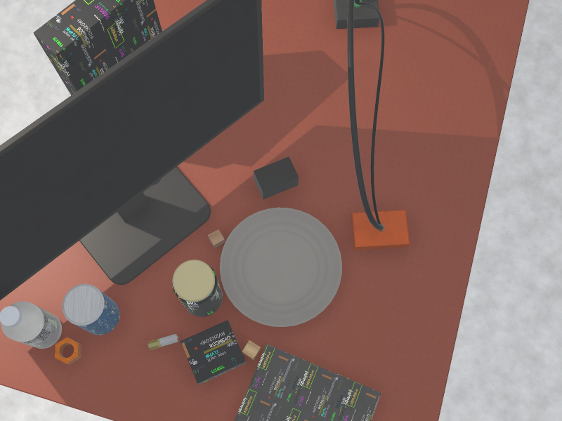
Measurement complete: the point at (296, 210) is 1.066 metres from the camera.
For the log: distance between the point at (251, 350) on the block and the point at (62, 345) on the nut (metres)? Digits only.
0.278
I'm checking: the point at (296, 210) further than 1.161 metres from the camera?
No.
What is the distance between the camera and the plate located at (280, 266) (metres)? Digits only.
1.052
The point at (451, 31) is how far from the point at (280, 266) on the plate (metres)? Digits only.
0.516
